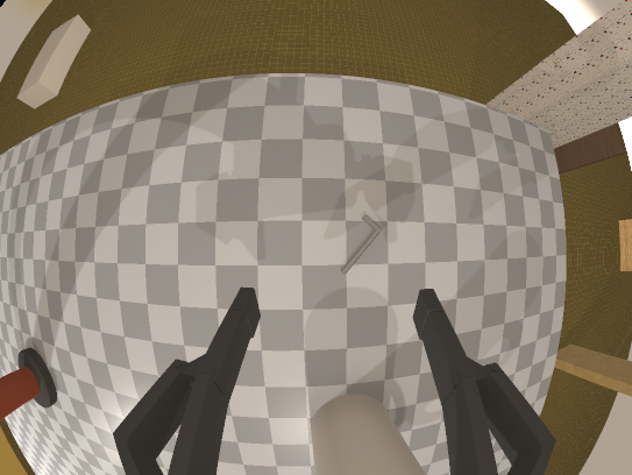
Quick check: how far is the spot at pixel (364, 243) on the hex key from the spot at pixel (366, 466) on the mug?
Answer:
approximately 6.5 inches
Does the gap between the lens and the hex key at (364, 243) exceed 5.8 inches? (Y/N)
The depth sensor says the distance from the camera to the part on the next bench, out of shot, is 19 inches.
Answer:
Y
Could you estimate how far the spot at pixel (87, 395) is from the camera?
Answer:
approximately 6.9 inches
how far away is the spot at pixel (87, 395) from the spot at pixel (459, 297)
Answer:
approximately 17.4 inches
